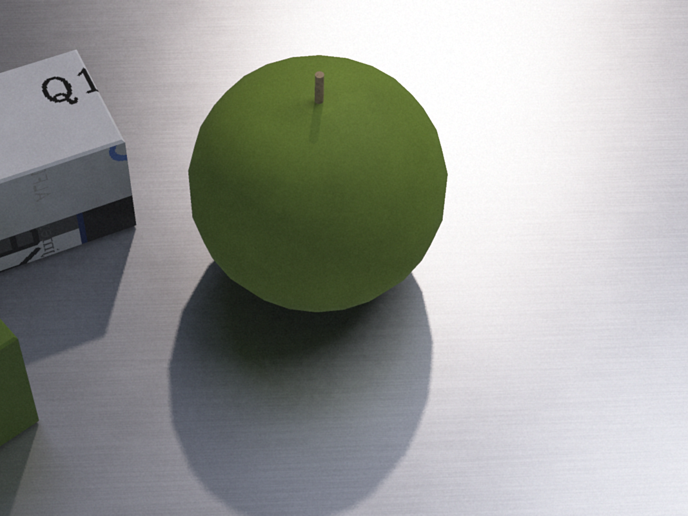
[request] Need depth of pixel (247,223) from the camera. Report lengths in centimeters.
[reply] 42 centimetres.
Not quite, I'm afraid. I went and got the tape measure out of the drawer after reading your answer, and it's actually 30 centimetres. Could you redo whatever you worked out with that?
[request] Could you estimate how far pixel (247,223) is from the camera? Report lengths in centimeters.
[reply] 30 centimetres.
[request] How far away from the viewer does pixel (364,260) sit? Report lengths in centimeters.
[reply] 30.2 centimetres.
